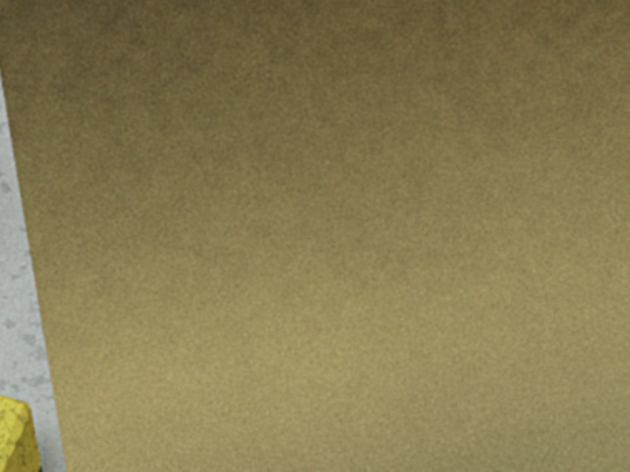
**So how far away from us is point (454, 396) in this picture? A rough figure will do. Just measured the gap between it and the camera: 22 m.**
That 22 m doesn't fit this picture. I'd estimate 22 inches.

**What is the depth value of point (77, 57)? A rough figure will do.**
The camera is 18 inches from point (77, 57).

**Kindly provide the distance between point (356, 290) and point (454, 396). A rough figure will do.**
Close to 2 inches.

